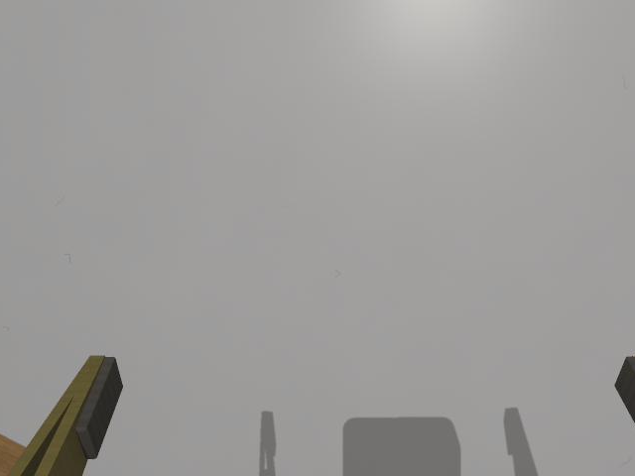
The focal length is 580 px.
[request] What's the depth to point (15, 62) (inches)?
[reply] 10.8 inches
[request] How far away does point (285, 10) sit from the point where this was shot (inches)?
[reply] 9.8 inches
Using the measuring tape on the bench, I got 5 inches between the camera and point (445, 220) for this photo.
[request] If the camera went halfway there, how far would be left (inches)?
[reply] 2.5 inches
